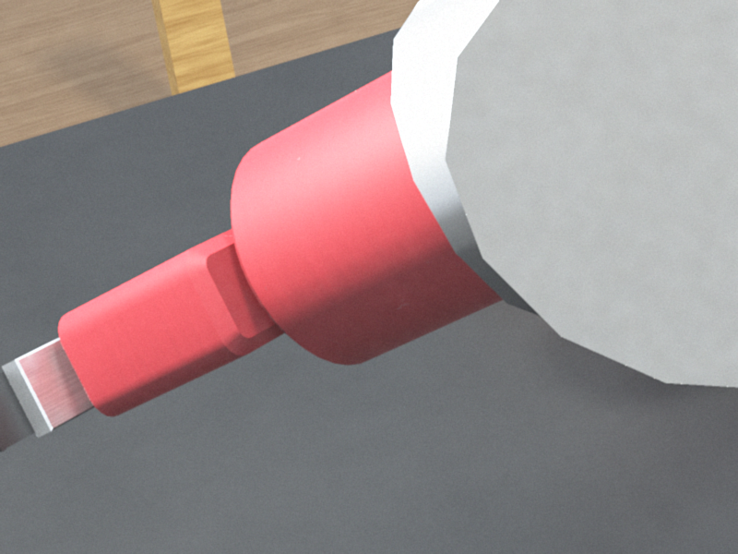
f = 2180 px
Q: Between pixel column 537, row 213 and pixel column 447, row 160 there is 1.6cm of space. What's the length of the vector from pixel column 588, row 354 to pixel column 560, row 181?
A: Roughly 30.3cm.
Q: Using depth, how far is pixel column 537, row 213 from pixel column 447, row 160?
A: 1.6cm.
